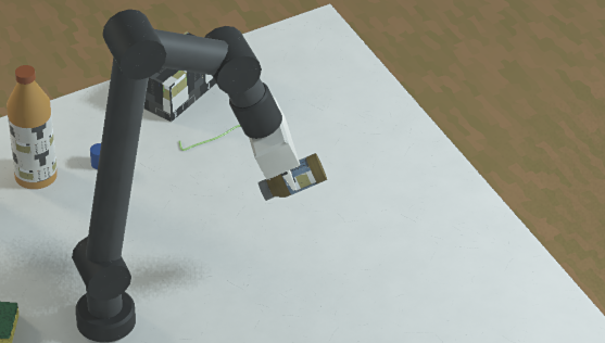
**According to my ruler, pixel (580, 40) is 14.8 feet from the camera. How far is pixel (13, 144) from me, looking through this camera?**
10.6 feet.

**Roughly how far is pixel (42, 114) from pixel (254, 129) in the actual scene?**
It comes to 1.1 feet.

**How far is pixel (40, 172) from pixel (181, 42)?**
1.5 feet

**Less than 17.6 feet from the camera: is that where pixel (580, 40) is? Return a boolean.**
true

